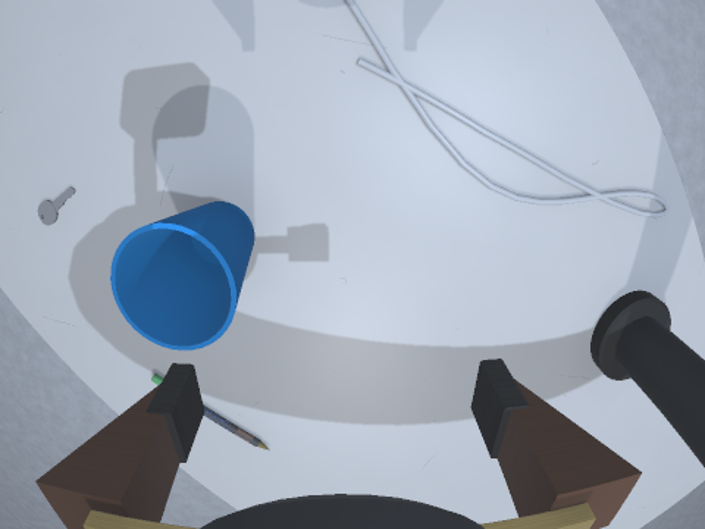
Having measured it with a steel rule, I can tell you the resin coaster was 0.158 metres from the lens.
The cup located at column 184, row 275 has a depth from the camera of 0.279 metres.
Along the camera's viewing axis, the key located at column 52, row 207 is 0.29 metres out.
